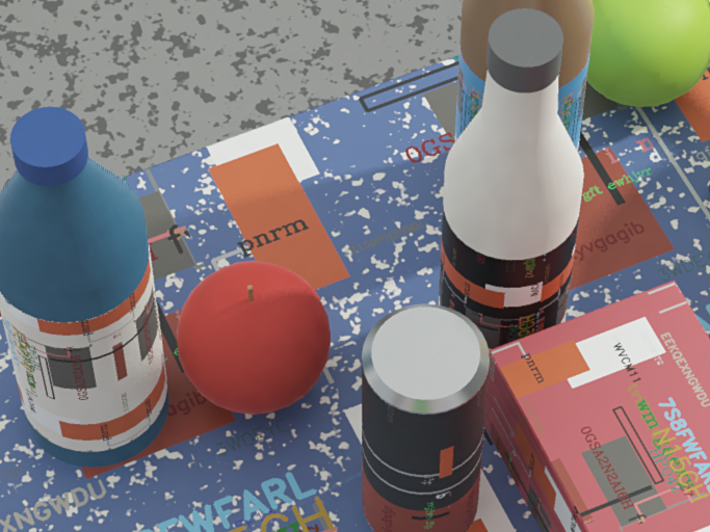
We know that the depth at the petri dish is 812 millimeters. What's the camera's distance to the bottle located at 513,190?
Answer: about 1018 millimeters
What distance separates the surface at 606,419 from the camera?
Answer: about 1063 millimeters
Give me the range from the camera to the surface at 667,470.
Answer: about 1048 millimeters
